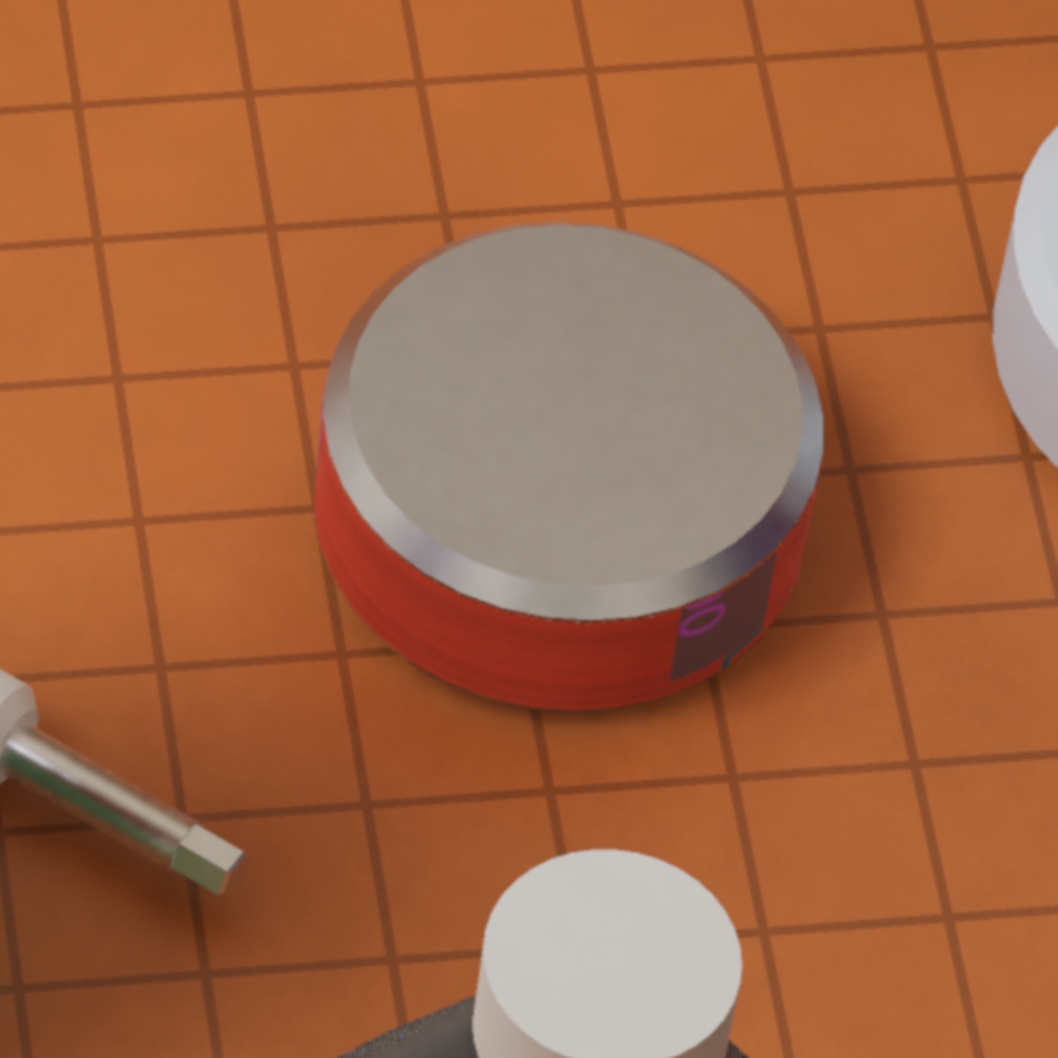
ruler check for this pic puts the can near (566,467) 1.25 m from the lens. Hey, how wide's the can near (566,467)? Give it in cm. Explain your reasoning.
Depth = 125.0 cm, as given
Opposite edges: (322, 420), (811, 514)
Size in pixels = sqrt((811 - 322)**2 + (514 - 420)**2) = 498 px
Focal length ~ 7390 px
Actual size = depth * size in pixels / focal length = 125.0 * 498 / 7390 = 8.4 cm
